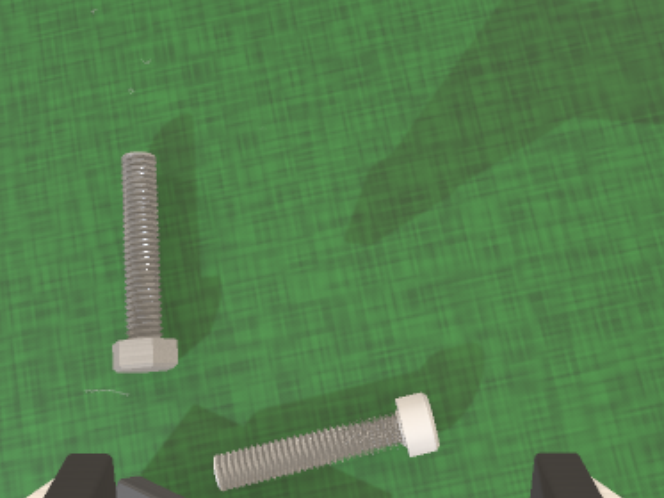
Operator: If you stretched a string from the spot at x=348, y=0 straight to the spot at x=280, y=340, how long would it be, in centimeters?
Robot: 10.6 centimetres
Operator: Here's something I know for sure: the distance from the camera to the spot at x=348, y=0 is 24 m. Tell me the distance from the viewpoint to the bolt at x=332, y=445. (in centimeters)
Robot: 19.7 centimetres
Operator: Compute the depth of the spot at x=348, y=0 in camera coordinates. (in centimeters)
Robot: Roughly 23.7 centimetres. The 24 m figure must have the wrong number or unit.
